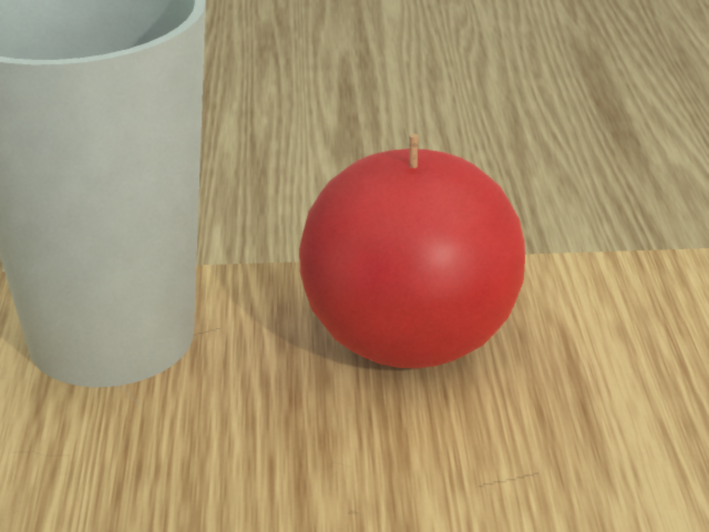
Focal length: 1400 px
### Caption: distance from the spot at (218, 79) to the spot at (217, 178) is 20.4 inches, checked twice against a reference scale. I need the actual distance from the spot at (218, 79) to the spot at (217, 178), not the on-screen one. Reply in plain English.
20.4 inches

